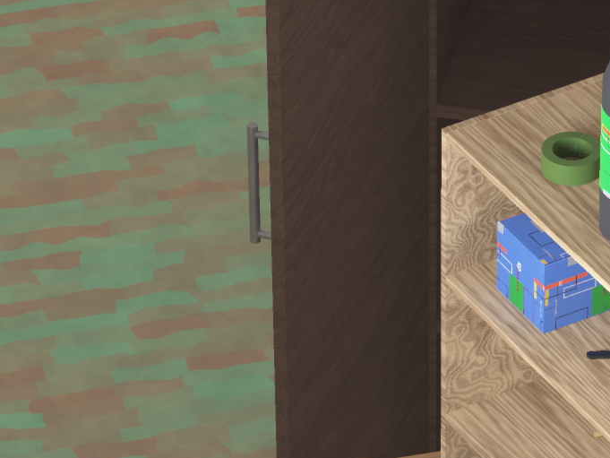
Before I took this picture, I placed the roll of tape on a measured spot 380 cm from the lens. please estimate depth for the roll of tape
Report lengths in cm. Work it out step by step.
Distance = 380.0 cm (from the question)
No estimate is needed, so the answer is 380.0 cm.
